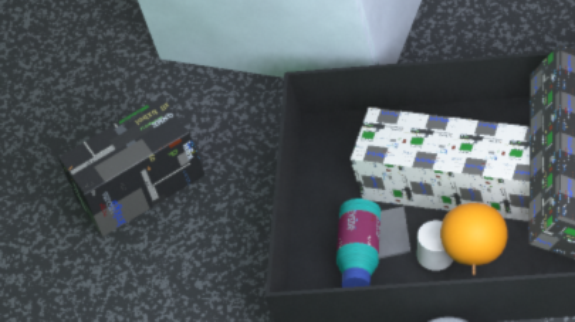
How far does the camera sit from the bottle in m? 2.97 m
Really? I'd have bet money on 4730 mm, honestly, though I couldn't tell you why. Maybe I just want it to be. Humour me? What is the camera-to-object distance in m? 2.97 m
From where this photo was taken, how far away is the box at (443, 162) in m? 2.99 m
